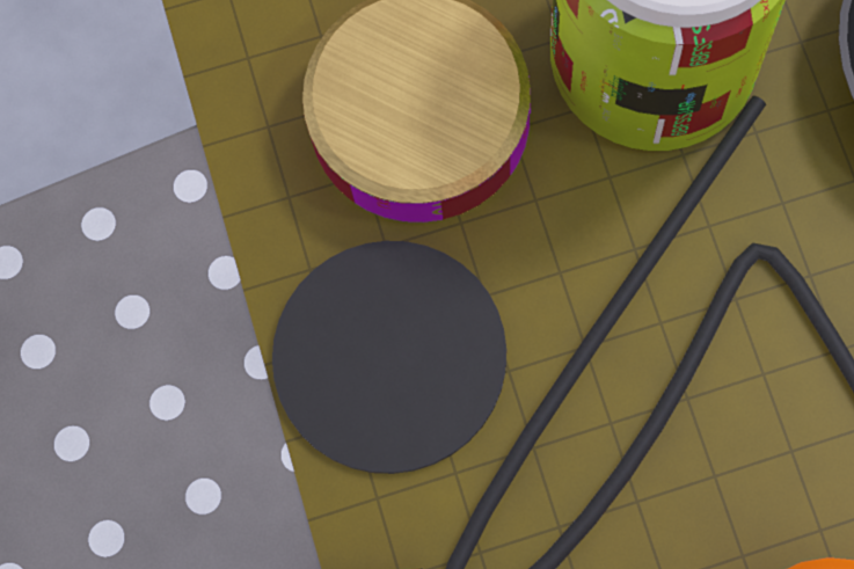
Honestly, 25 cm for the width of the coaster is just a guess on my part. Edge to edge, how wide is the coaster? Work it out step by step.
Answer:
Depth ≈ 69.8 cm
Edges: (272, 357), (505, 357)
Span in the image = 505 - 272 = 233 px
Focal length ≈ 1880 px
Real span = depth * span in the image / focal length = 69.8 * 233 / 1880 = 8.7 cm
